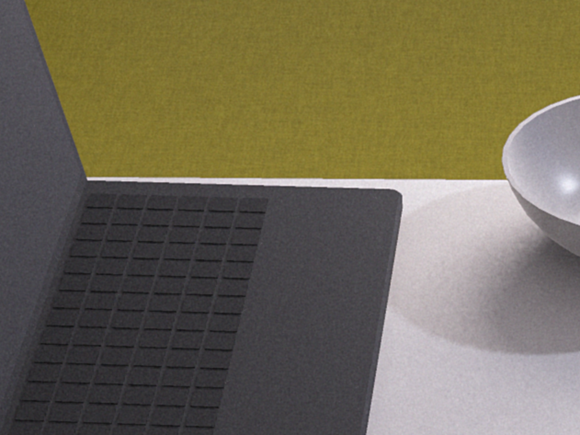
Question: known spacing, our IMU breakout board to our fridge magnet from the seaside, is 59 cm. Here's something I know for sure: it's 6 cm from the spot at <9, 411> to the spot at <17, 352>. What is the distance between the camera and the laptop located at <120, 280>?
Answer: 239 cm

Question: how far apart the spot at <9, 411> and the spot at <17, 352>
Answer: 6 cm

